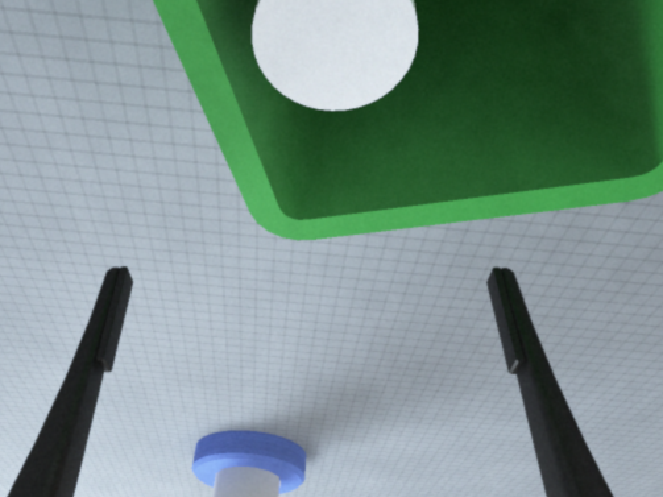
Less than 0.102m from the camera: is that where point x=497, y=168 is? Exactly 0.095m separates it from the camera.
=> Yep.
